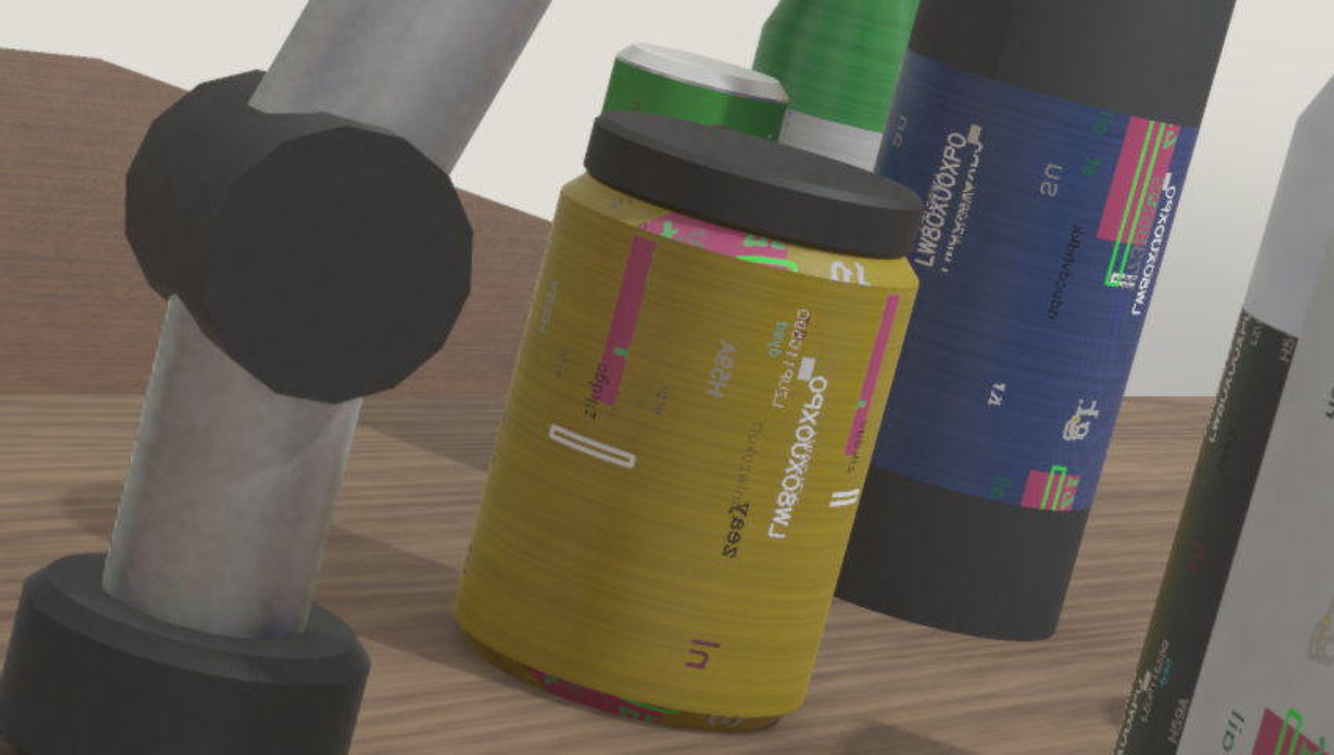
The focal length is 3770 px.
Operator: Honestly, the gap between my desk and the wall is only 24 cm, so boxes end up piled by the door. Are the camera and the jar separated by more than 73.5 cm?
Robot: yes
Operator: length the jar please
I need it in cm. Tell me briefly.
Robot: The longest visible dimension of the jar is 14.7 cm.
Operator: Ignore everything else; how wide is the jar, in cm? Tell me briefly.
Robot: In reality, the jar is 8.7 cm wide.
